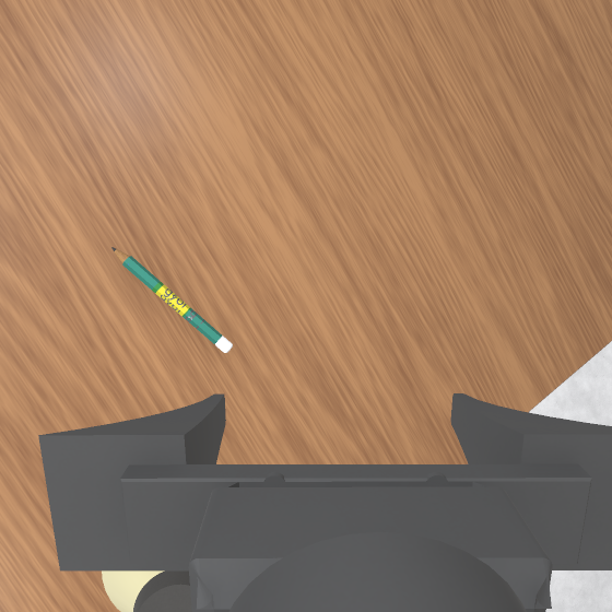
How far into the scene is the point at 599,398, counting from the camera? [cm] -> approximately 141.6 cm
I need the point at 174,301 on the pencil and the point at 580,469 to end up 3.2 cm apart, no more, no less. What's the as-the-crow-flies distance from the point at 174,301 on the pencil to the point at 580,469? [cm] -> approximately 30.8 cm
